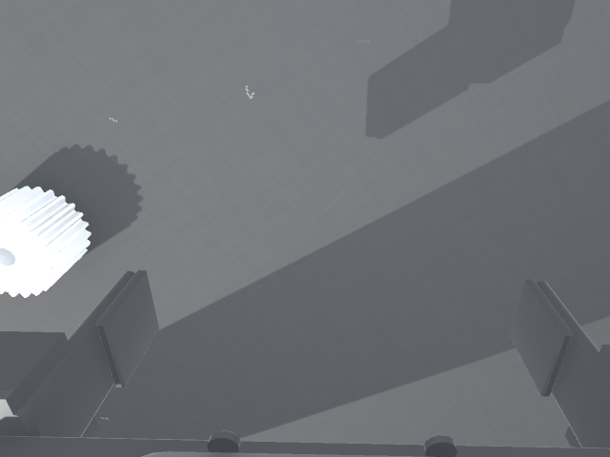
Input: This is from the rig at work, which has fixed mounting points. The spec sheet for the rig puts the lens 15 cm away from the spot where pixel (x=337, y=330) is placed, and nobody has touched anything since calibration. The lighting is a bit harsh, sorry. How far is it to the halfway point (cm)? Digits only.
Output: 7.5
